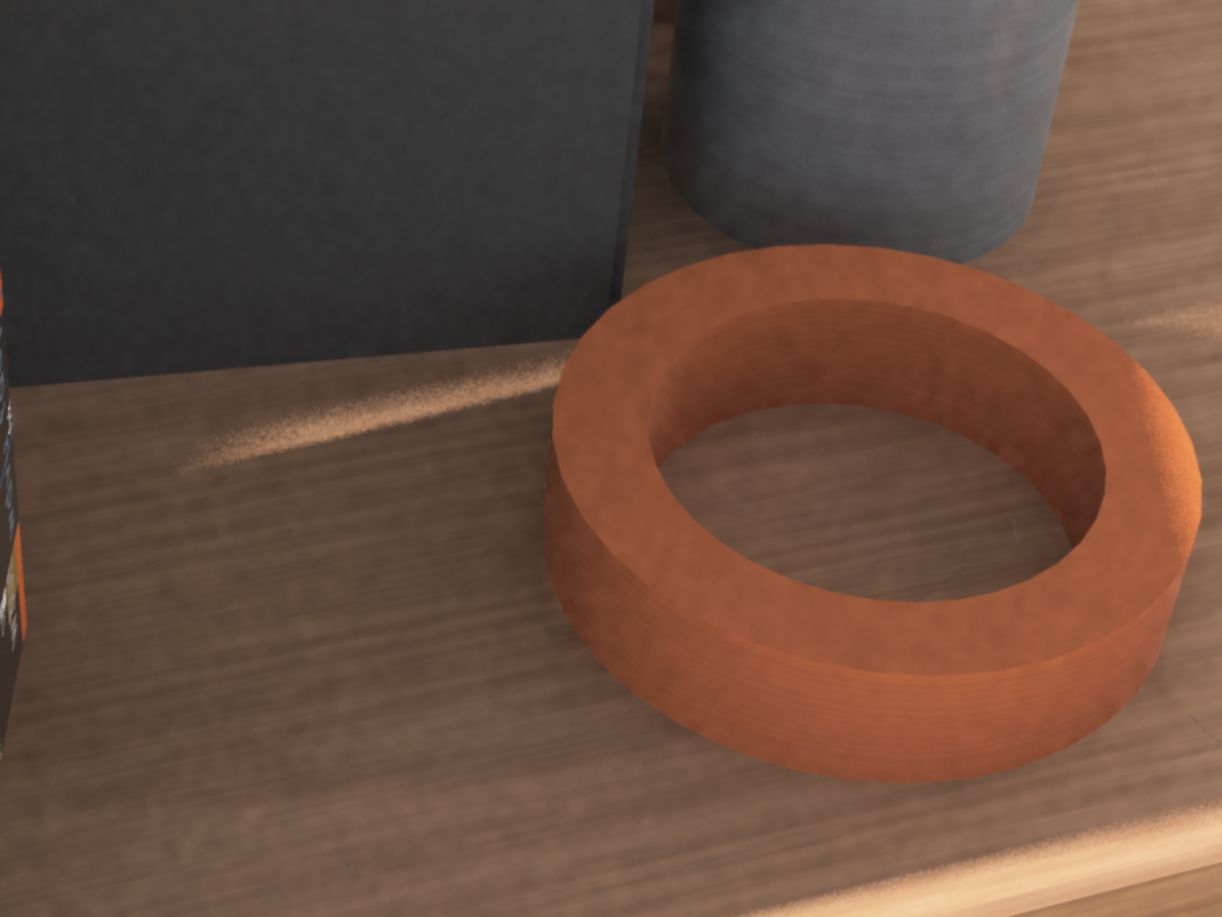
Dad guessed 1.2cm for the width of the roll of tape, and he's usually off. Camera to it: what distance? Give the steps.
Physical size ≈ 10.4 cm
Endpoints: (552, 419), (1173, 606)
Size in pixels = √((1173 - 552)² + (606 - 419)²) = 649 px
Focal length ≈ 2750 px
Depth = focal length · physical size / size in pixels = 2750 · 10.4 / 649 = 44.1 cm
